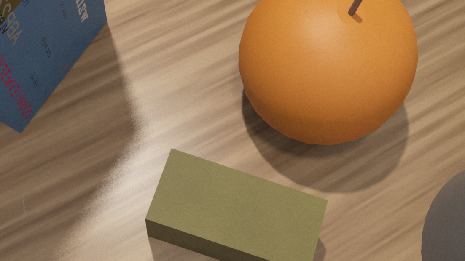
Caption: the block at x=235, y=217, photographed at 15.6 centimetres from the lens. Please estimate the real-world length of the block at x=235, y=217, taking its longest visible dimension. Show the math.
Distance from the camera ≈ 15.6 cm (your figure)
Edges: (155, 190), (316, 244)
Size in the image = √((316 − 155)² + (244 − 190)²) = 170 px
Focal length ≈ 550 px
True size = distance from the camera × size in the image ÷ focal length = 15.6 × 170 ÷ 550 = 4.8 cm
